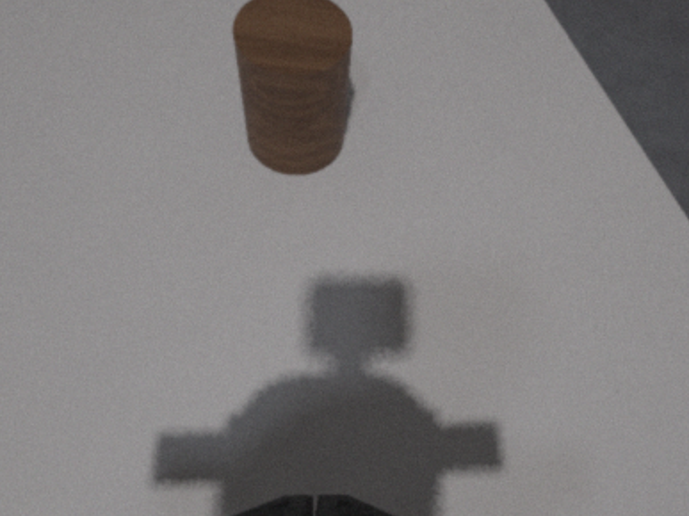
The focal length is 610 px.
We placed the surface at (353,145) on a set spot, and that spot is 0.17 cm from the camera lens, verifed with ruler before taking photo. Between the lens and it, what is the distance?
Roughly 27.5 cm. The 0.17 cm figure must have the wrong number or unit.

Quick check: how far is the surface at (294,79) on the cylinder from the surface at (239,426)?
About 12.3 cm, straight-line.

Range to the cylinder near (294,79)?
Depth: 21.2 cm.

